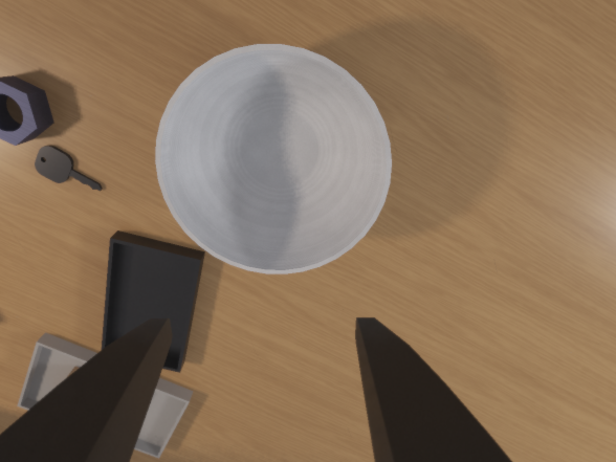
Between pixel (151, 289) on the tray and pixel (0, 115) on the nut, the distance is 16.7cm.
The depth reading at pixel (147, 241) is 32.5cm.
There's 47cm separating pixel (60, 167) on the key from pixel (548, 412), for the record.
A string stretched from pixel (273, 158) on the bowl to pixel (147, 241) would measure 12.2cm.
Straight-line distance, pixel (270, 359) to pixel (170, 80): 24.8cm.
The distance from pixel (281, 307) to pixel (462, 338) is 15.8cm.
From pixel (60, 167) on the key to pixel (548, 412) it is 47cm.
